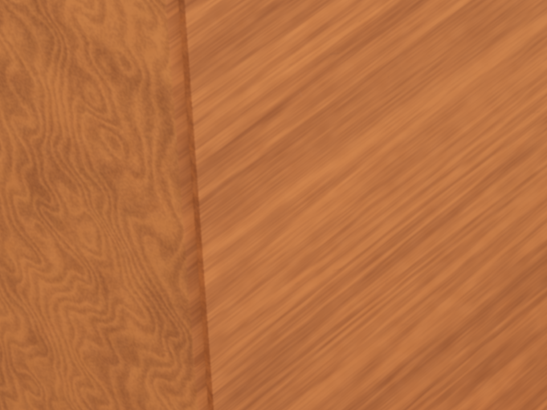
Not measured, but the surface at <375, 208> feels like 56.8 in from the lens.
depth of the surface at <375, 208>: 43.3 in
